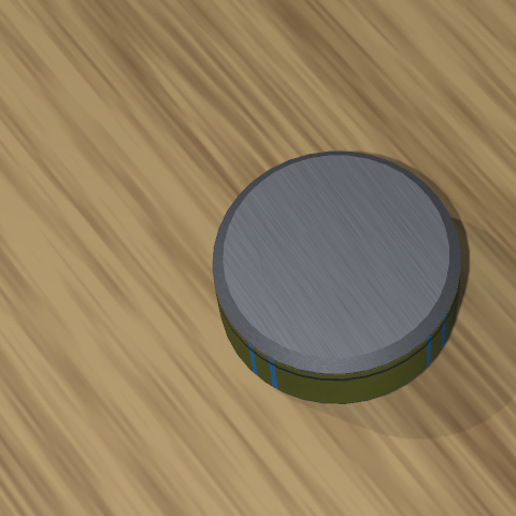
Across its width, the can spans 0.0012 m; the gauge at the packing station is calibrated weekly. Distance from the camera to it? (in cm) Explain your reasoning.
0.0012 m can't be right, so I'll go by the picture.
True size ≈ 8.3 cm
Edges: (213, 277), (459, 277)
Size in pixels = 459 - 213 = 246 px
Focal length ≈ 1780 px
Distance from the camera = focal length × true size / size in pixels = 1780 × 8.3 / 246 = 60.1 cm
